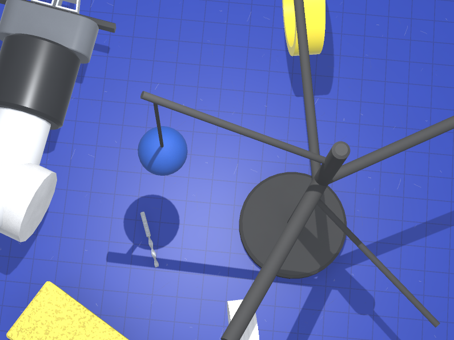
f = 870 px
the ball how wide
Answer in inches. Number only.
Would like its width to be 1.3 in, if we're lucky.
1.5
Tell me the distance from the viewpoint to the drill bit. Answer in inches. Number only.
34.3
